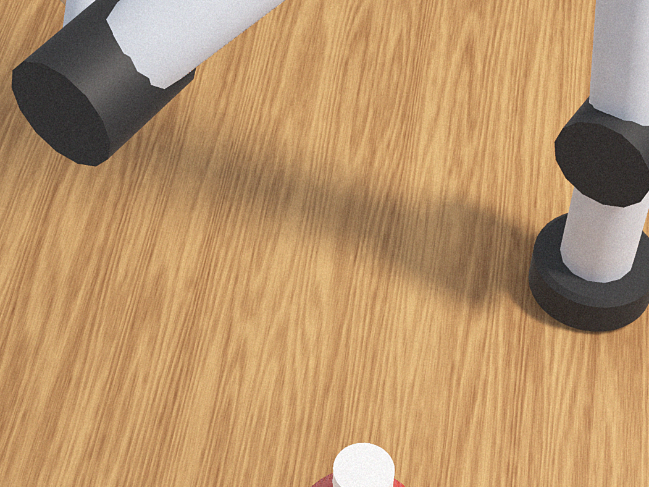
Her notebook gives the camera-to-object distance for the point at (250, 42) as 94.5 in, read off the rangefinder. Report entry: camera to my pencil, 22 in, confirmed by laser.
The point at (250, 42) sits 94.5 in from the camera.
